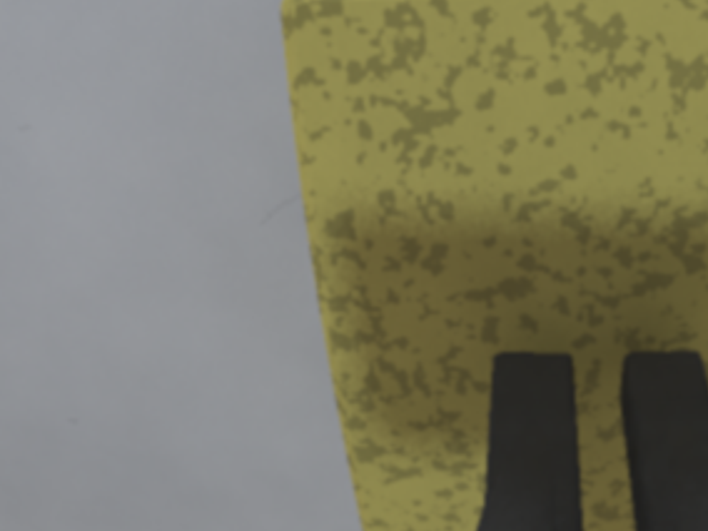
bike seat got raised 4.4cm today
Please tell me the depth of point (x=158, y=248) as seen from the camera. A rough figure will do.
16cm
